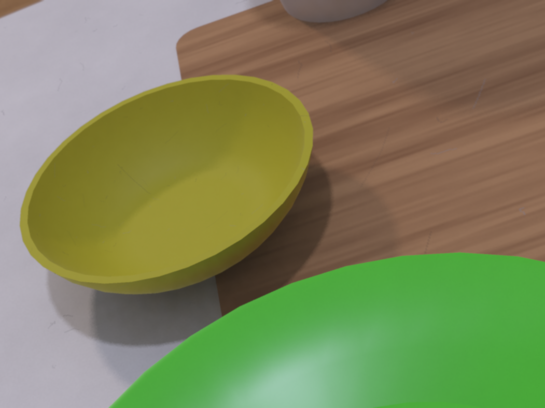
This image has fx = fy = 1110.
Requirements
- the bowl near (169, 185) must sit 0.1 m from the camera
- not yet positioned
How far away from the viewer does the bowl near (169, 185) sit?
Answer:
about 0.428 m
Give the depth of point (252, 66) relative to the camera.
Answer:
about 0.481 m
